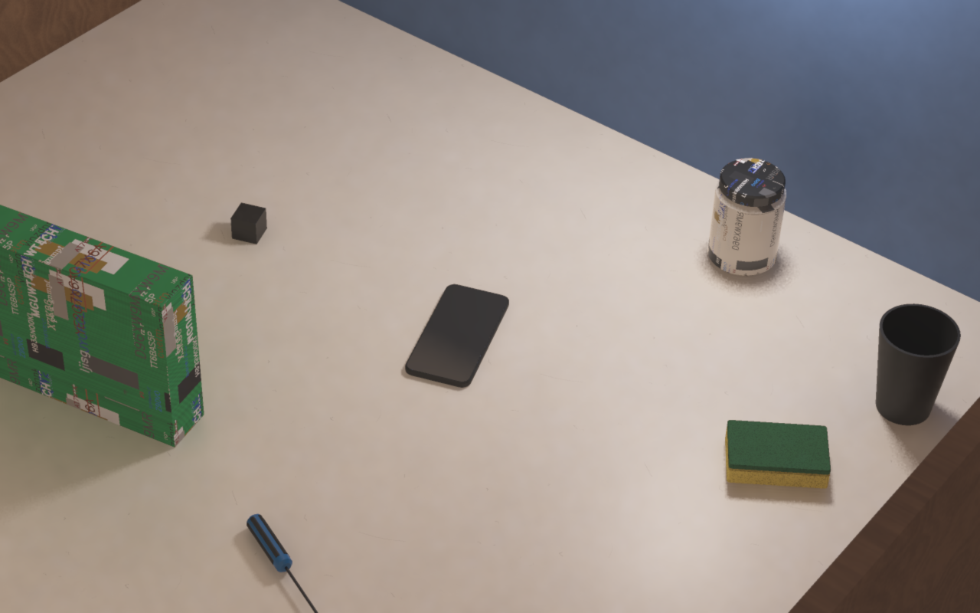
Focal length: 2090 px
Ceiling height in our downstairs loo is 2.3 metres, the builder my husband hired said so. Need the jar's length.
0.13 metres or so.
